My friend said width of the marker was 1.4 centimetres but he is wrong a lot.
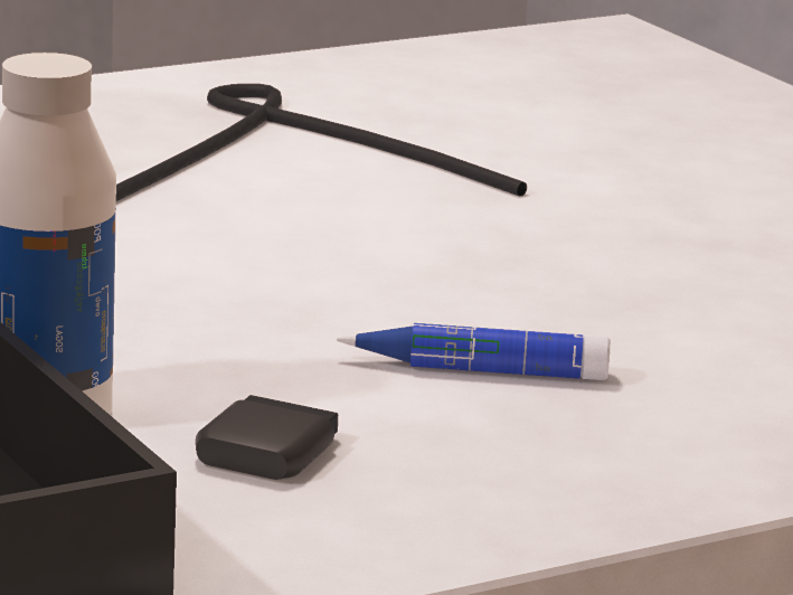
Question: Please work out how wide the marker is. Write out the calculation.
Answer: Distance ≈ 107.0 cm
Edges: (471, 371), (474, 327)
Apparent span = √((474 - 471)² + (371 - 327)²) = 44 px
Focal length ≈ 2920 px
Physical span = distance × apparent span / focal length = 107.0 × 44 / 2920 = 1.6 cm
